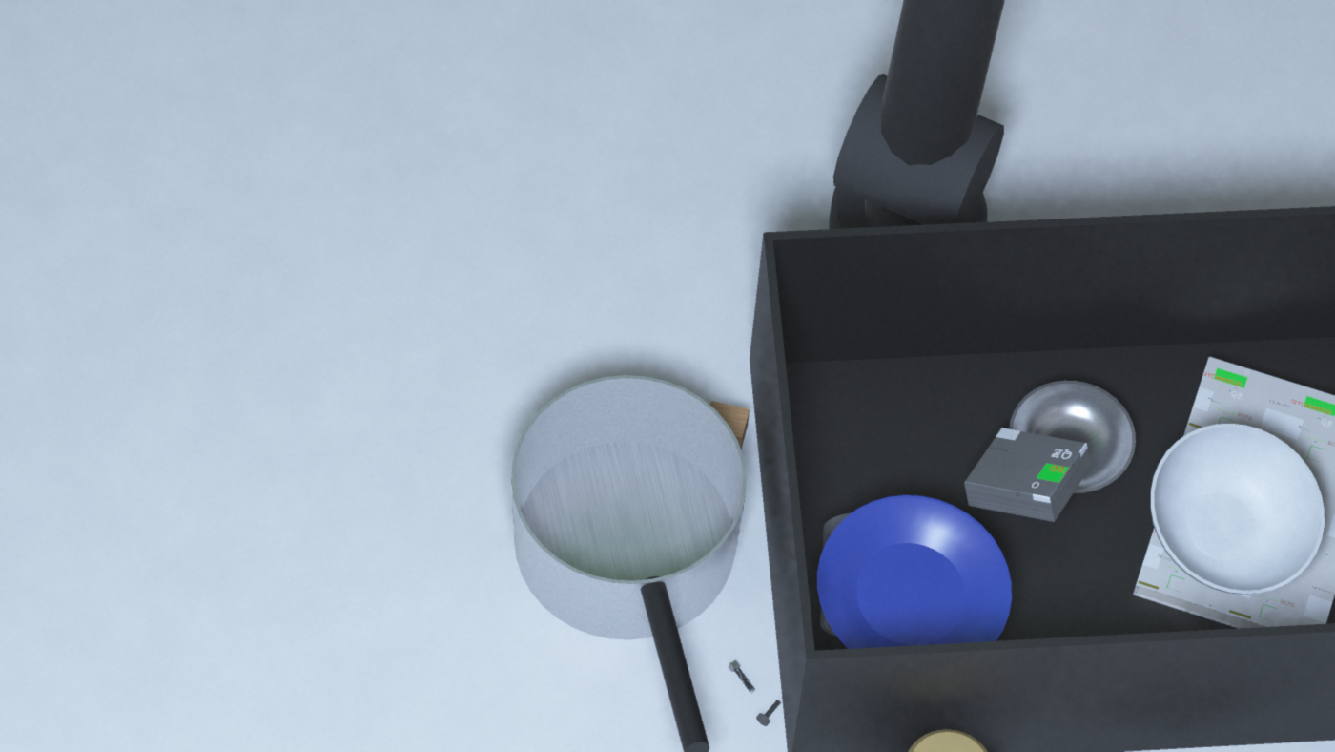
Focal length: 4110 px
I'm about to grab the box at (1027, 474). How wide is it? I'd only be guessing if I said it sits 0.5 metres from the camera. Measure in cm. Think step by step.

Depth ≈ 354.6 cm
Opposite edges: (977, 465), (1078, 484)
Size in pixels = sqrt((1078 - 977)^2 + (484 - 465)^2) = 103 px
Actual size = depth * size in pixels / focal length = 354.6 * 103 / 4110 = 8.9 cm
